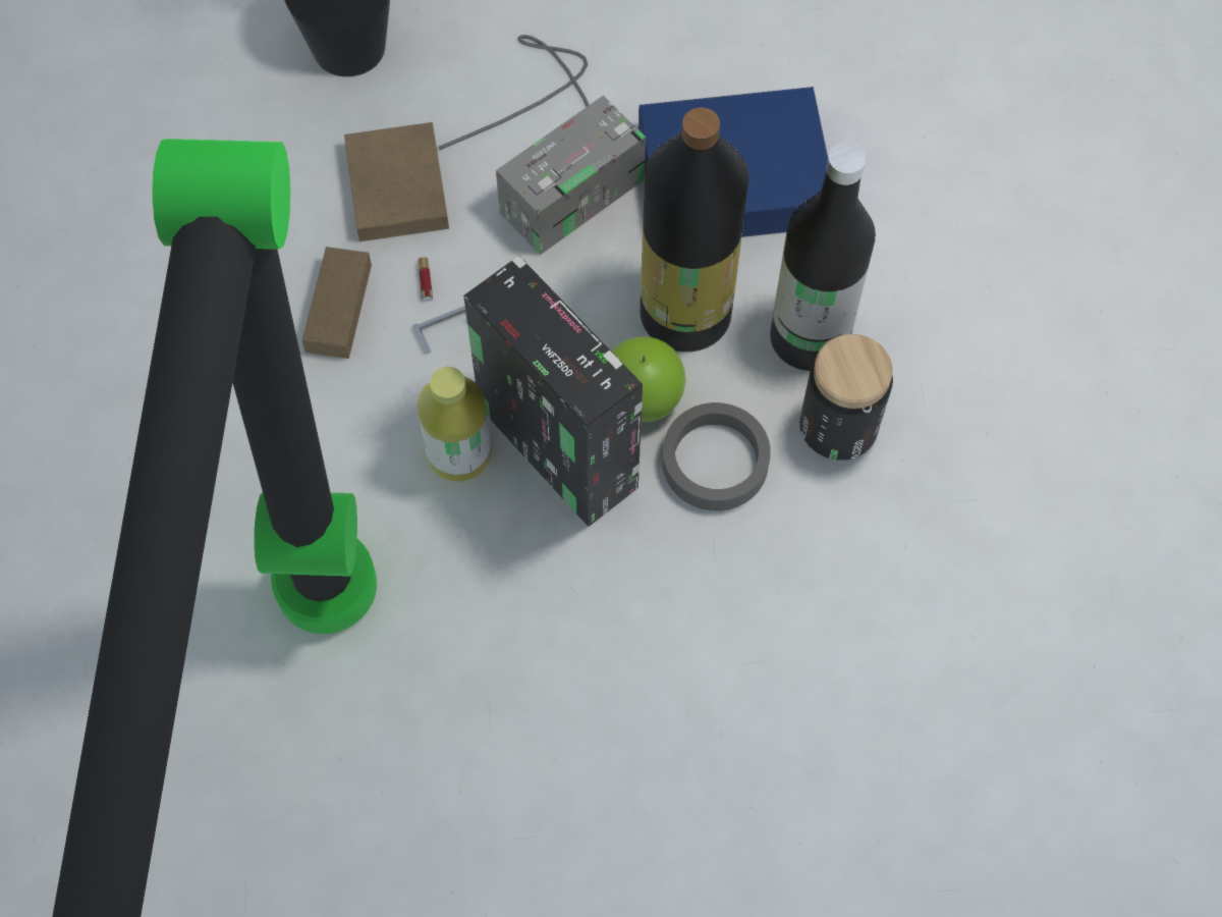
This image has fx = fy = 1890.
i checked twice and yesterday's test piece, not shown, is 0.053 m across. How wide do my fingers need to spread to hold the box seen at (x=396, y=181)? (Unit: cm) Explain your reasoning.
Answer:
Distance: about 183.8 cm
Edge pixels: (352, 188), (440, 175)
Span in the image = sqrt((440 - 352)^2 + (188 - 175)^2) = 89 px
Real span = distance * span in the image / focal length = 183.8 * 89 / 1890 = 8.7 cm
